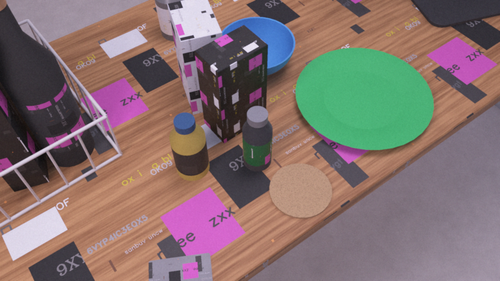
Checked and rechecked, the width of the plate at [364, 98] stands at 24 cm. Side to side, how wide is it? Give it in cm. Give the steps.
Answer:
Physical span = 24.0 cm (given)
There's nothing to calculate: the width is 24.0 cm.
